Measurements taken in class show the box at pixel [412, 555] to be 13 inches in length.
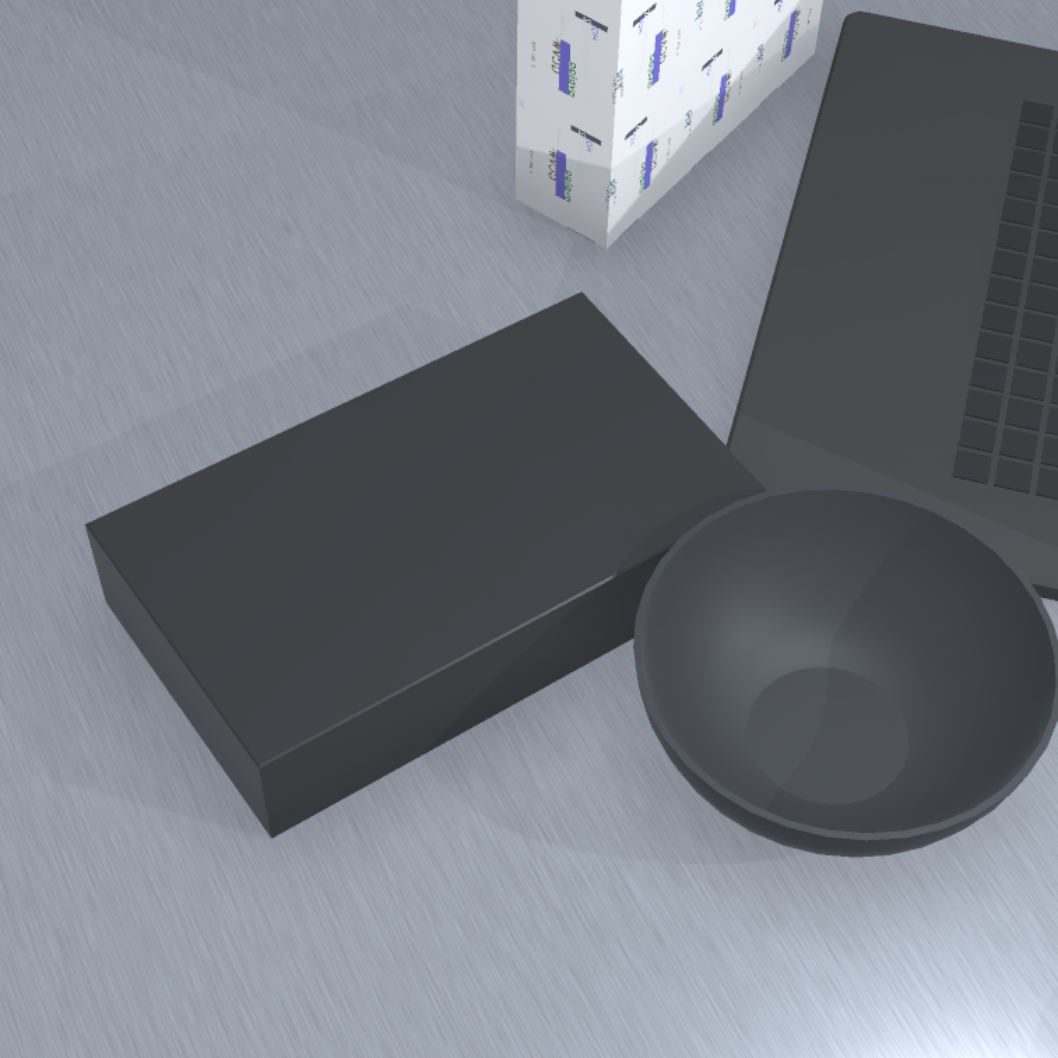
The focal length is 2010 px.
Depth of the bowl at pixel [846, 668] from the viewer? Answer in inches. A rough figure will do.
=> 45
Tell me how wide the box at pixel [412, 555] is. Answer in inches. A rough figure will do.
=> 8
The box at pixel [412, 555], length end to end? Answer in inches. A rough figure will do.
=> 13
